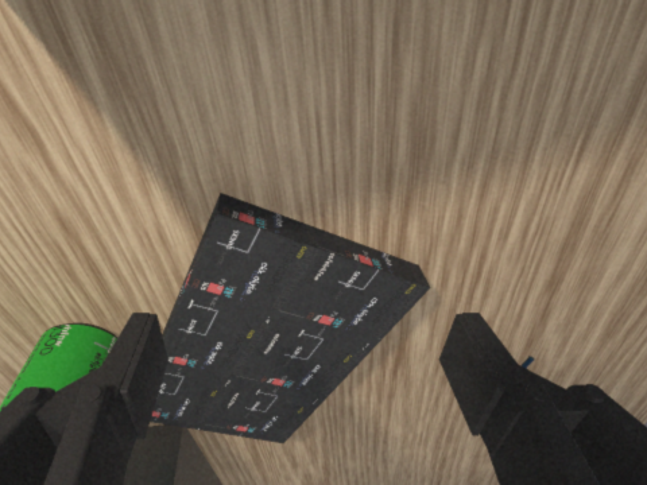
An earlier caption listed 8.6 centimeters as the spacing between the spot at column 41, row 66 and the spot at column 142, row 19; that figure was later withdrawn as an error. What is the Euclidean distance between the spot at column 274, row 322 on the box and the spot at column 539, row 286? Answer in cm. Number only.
16.8

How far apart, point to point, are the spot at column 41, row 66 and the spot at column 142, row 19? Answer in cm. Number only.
4.4

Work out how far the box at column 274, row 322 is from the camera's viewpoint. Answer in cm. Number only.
20.4

